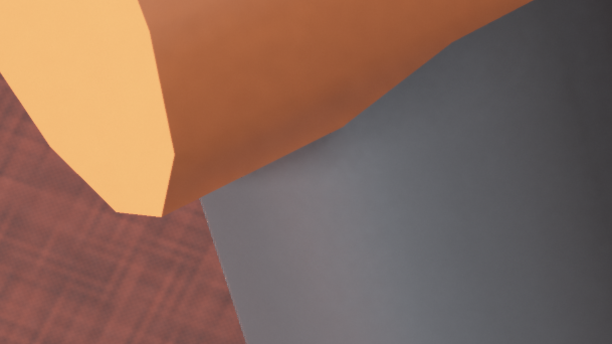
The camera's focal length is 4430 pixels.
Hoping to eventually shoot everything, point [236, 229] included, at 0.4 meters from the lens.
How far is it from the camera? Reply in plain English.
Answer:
Maybe 0.559 meters.
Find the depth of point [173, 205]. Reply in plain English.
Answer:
Close to 0.527 meters.
